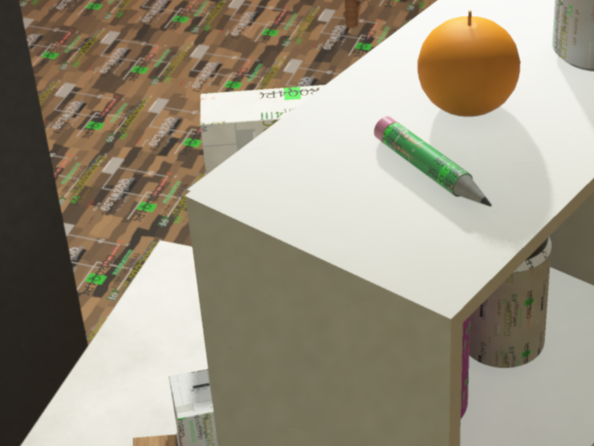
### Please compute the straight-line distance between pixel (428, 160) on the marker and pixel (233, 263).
~13.4 cm

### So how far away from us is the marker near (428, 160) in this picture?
~88.8 cm

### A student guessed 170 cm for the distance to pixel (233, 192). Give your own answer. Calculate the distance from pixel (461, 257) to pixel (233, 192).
~15 cm

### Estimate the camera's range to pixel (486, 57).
~90.5 cm

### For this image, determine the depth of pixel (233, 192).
~89.7 cm

